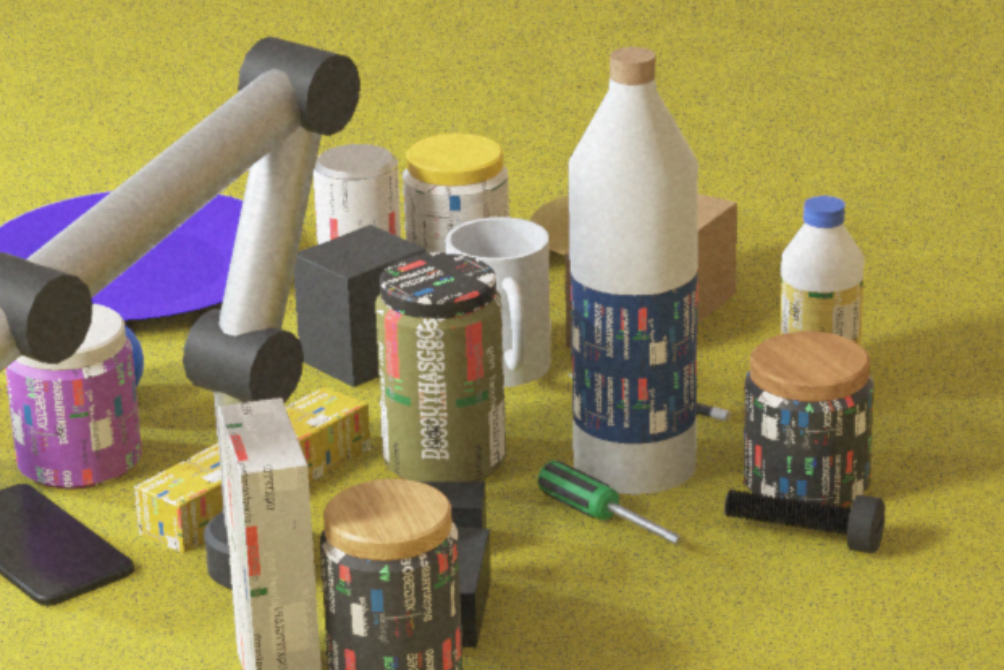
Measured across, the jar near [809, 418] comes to 9 centimetres.
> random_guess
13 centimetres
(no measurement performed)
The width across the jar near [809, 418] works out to 9 centimetres.
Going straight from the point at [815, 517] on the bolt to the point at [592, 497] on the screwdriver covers 15 centimetres.
